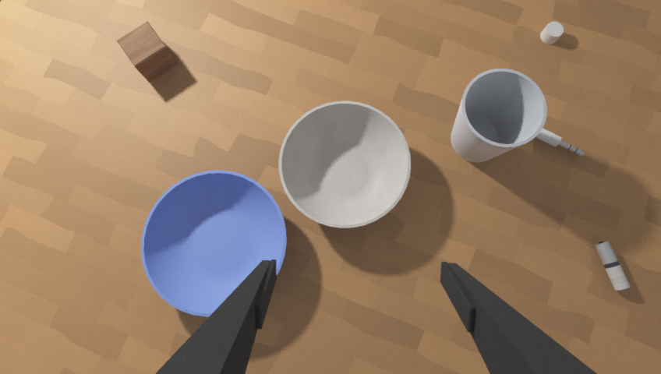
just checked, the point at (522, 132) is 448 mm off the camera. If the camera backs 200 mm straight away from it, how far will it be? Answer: 648 mm
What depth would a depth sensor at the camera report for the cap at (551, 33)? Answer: 518 mm
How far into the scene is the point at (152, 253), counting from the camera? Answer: 457 mm
